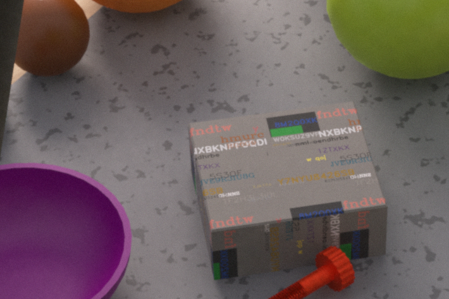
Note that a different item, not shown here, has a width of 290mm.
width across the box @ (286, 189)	80mm
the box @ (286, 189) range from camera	782mm
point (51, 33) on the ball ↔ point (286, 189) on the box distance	154mm
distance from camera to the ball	853mm
